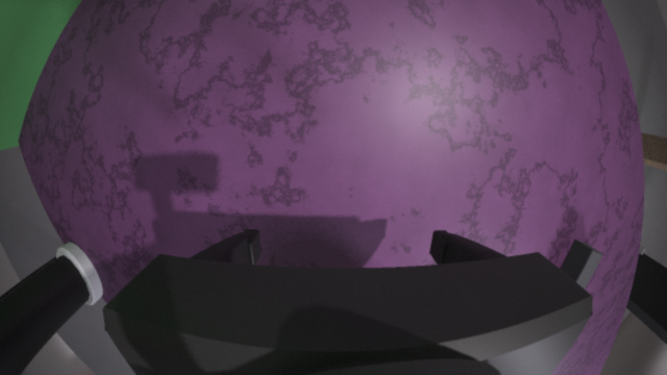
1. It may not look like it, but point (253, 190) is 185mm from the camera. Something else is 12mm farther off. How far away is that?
197mm
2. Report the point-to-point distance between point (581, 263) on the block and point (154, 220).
454mm
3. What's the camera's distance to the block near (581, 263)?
185mm
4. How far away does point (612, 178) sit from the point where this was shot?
186mm
